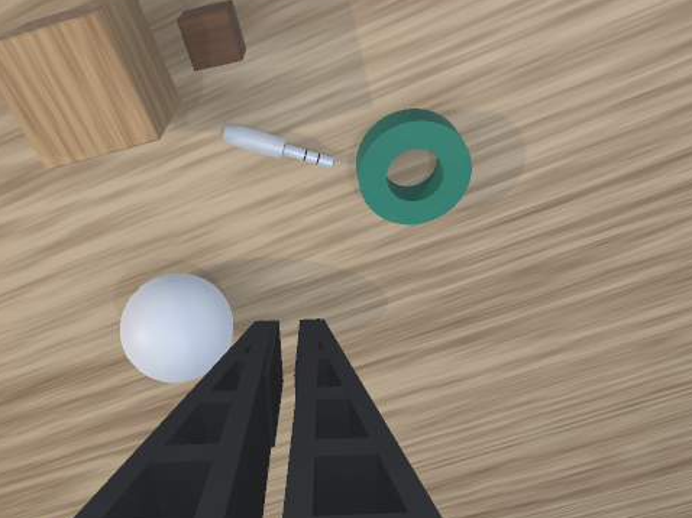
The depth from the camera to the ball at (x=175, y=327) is 0.3 m.
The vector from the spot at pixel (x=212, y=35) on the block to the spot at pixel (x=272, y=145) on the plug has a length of 0.06 m.
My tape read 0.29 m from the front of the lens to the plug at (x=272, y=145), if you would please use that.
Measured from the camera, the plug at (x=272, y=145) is 0.29 m away.
